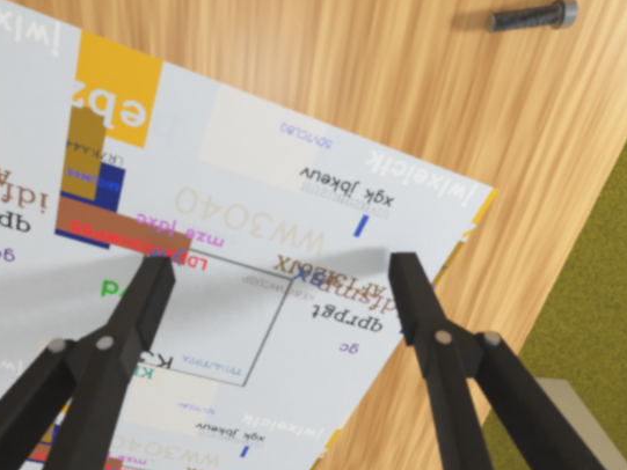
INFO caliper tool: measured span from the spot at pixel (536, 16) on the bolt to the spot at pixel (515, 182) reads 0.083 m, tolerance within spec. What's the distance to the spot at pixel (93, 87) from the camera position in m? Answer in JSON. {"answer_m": 0.189}
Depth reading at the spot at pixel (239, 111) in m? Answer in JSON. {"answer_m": 0.198}
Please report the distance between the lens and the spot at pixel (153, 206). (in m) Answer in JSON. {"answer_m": 0.221}
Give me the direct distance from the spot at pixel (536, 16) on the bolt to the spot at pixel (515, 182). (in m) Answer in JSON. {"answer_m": 0.083}
